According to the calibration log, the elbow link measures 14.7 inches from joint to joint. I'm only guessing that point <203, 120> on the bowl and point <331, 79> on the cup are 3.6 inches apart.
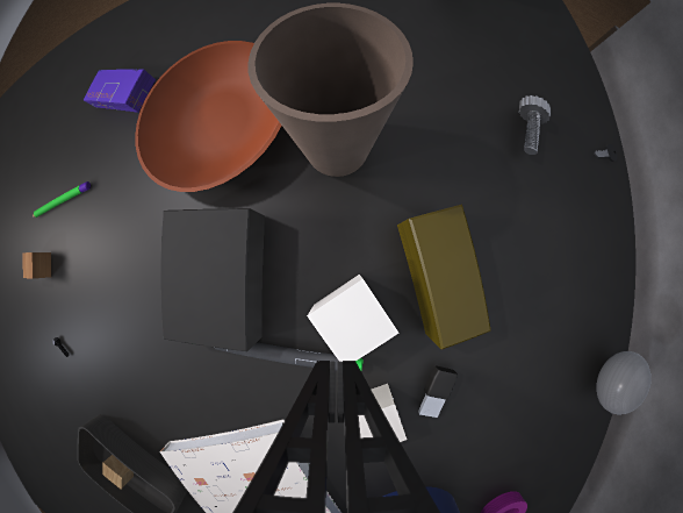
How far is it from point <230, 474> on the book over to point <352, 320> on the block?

7.1 inches

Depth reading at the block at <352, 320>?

6.4 inches

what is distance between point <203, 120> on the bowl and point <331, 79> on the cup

4.7 inches

